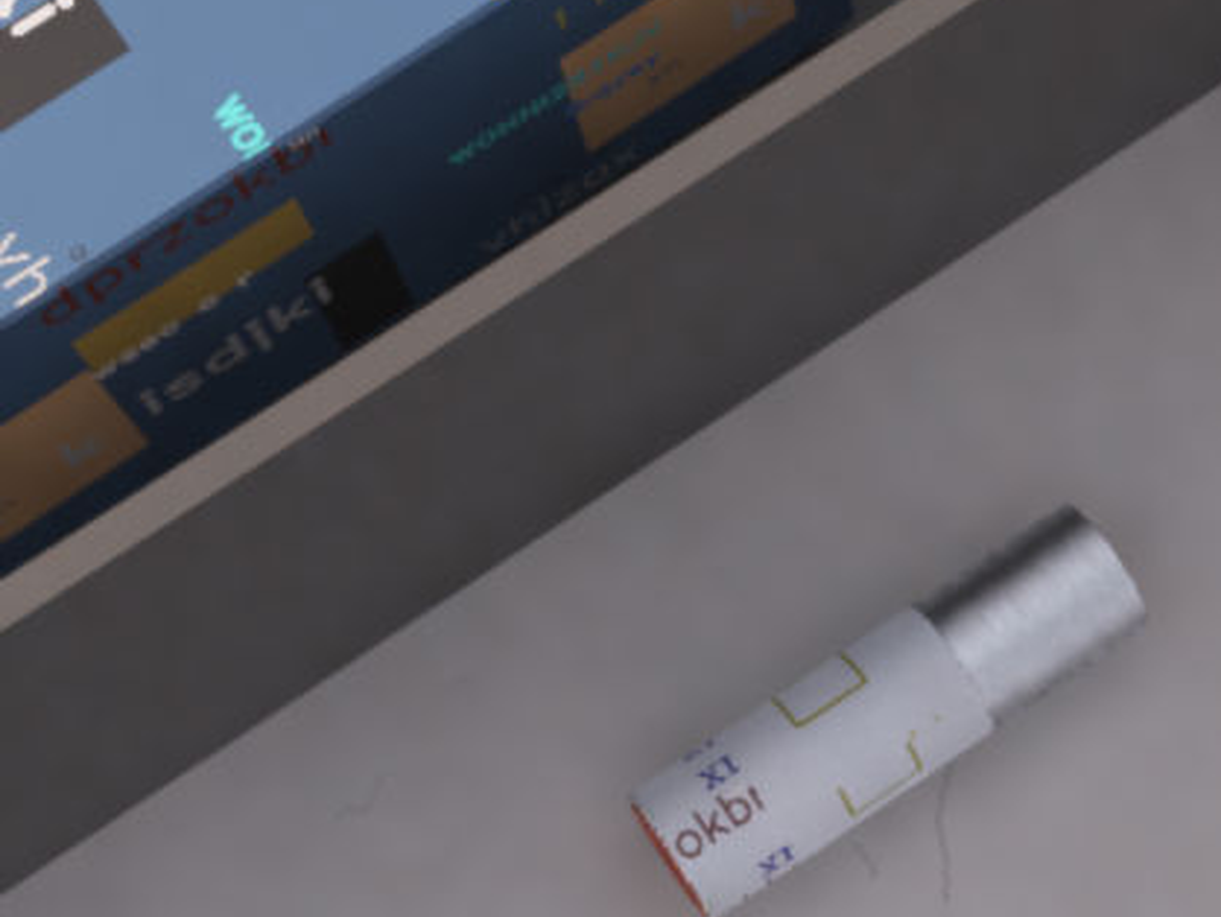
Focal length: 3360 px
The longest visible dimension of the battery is 65 mm.
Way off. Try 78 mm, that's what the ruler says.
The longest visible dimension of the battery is 78 mm.
